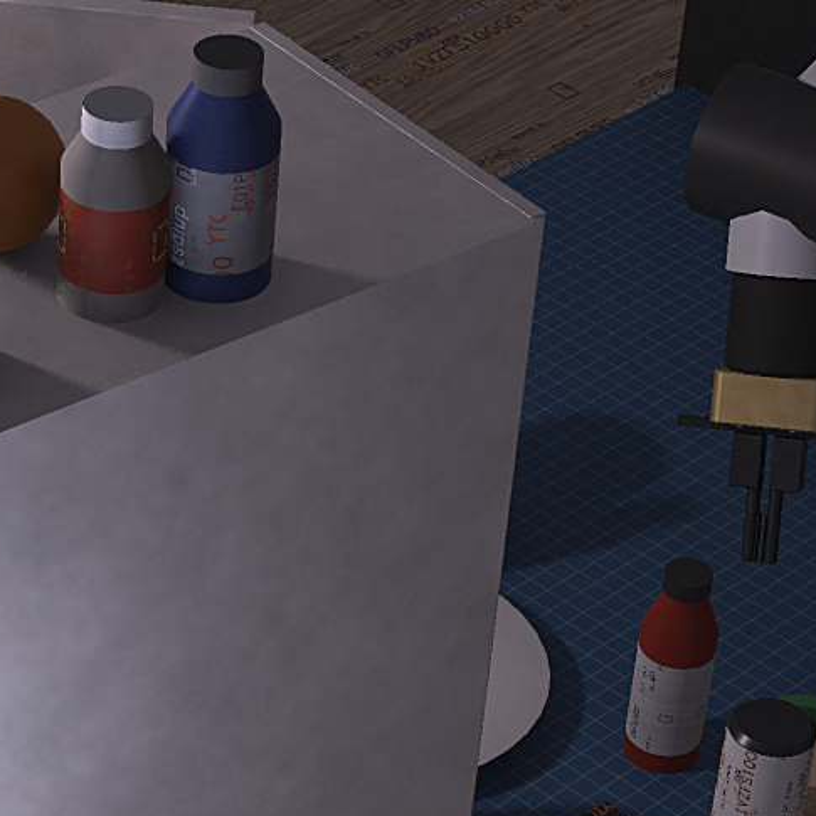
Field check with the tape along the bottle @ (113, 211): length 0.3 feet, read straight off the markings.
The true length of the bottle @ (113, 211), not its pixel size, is 0.3 feet.
